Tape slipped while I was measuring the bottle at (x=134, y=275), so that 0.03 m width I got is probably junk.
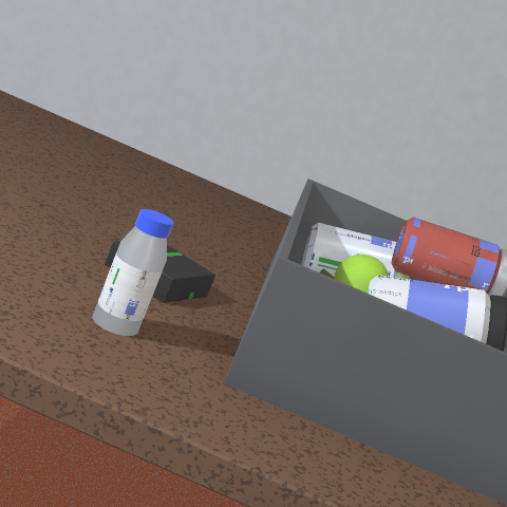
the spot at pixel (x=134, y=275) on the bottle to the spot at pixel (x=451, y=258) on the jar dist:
0.38 m
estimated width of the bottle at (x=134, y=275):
0.04 m
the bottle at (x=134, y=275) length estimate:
0.11 m
